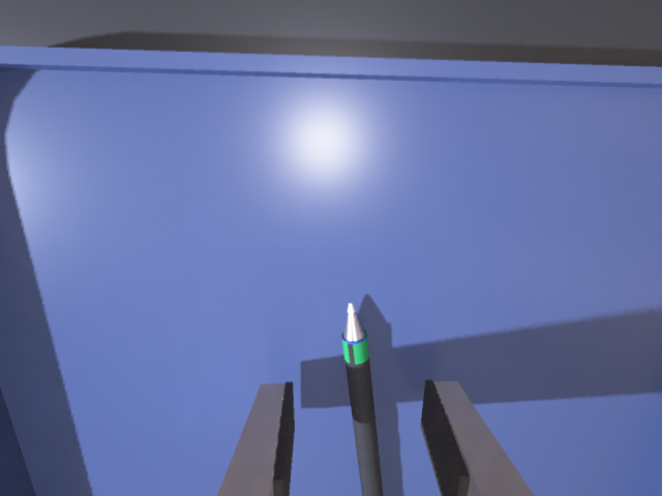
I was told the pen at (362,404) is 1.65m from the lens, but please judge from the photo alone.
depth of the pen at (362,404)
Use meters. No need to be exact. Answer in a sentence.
Seen from the camera, the pen at (362,404) lies at a depth of 0.11m.
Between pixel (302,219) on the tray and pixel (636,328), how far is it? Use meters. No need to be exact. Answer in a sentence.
The straight-line distance between pixel (302,219) on the tray and pixel (636,328) is 0.1m.
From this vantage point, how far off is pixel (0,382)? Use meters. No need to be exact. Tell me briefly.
The distance between the lens and pixel (0,382) is 0.12m.
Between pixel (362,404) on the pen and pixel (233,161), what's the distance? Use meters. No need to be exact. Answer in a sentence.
The distance from pixel (362,404) on the pen to pixel (233,161) is 0.08m.
